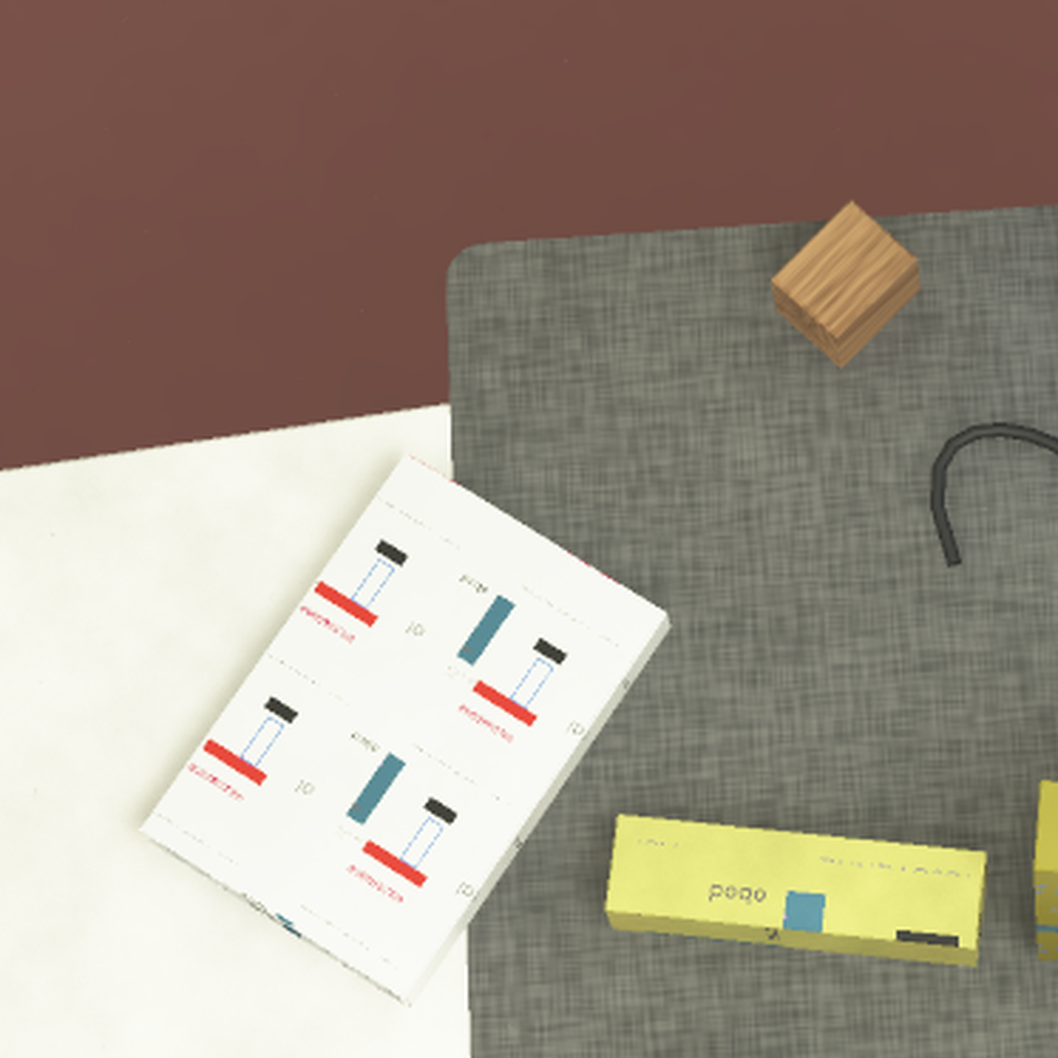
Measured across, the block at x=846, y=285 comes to 0.06m.
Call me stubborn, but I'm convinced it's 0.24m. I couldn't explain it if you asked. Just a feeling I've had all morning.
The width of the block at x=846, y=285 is 0.06m.
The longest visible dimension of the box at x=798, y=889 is 0.17m.
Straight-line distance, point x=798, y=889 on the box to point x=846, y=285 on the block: 0.29m.
